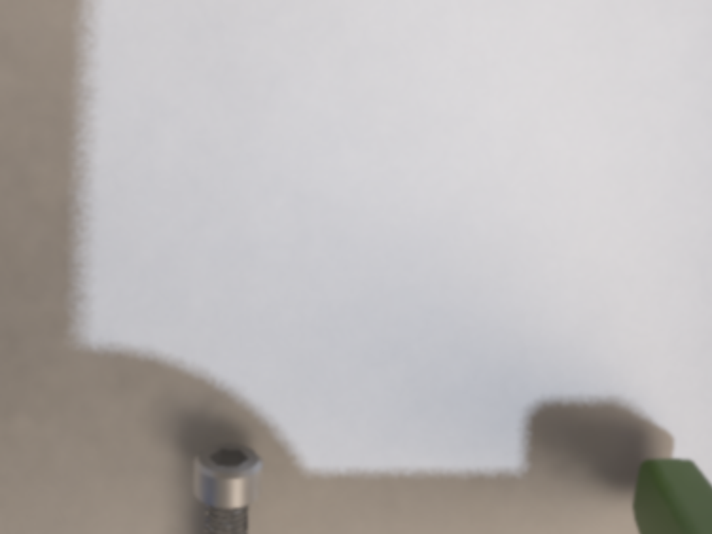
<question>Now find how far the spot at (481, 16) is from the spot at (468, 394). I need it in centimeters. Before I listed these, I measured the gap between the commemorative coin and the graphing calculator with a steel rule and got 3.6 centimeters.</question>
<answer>5 centimeters</answer>
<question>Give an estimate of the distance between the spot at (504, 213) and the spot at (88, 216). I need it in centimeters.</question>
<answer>5.4 centimeters</answer>
